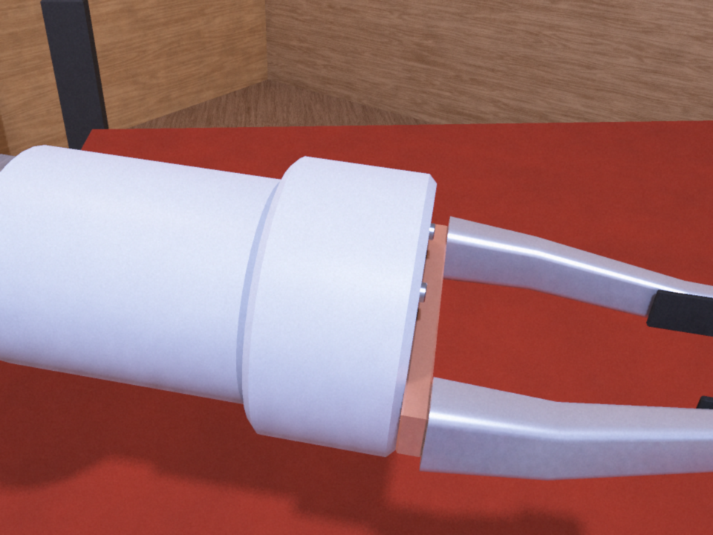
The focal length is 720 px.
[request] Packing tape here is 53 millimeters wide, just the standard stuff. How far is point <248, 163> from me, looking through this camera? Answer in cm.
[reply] Approximately 76.4 cm.
